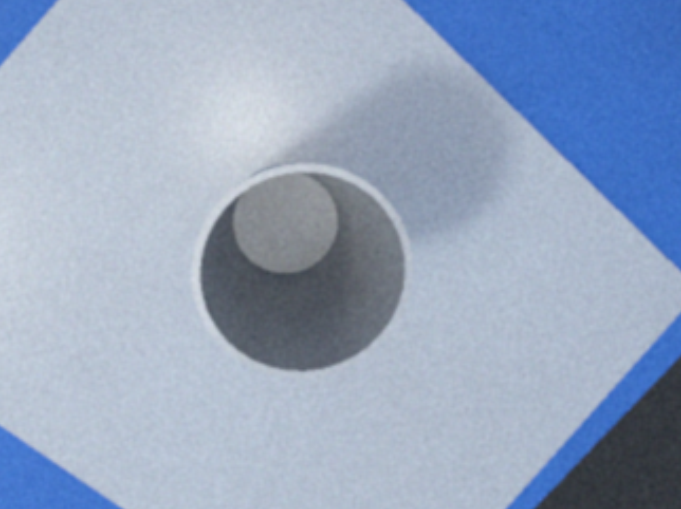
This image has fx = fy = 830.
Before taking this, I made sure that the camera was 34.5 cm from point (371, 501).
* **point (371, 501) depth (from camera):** 34.5 cm.
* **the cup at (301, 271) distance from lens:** 31.6 cm.
